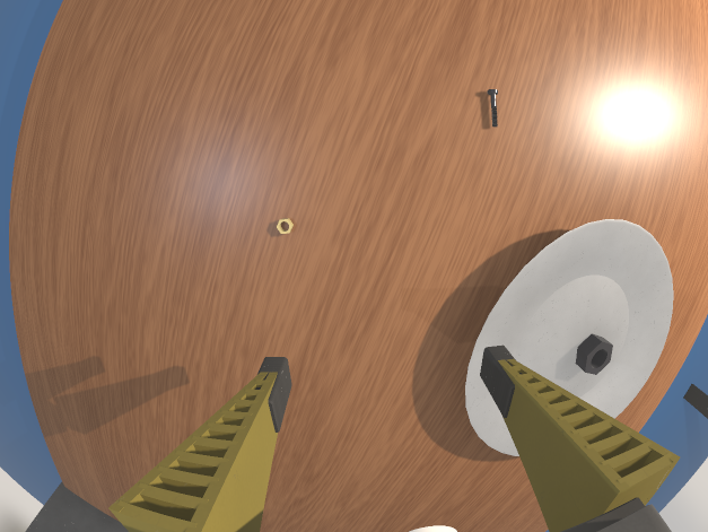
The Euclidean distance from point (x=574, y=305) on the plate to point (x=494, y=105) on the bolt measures 6.8 inches.
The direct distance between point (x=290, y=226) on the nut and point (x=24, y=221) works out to 12.2 inches.
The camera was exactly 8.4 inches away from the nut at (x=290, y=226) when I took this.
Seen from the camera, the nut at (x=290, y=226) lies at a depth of 8.4 inches.
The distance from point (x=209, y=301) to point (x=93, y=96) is 8.2 inches.
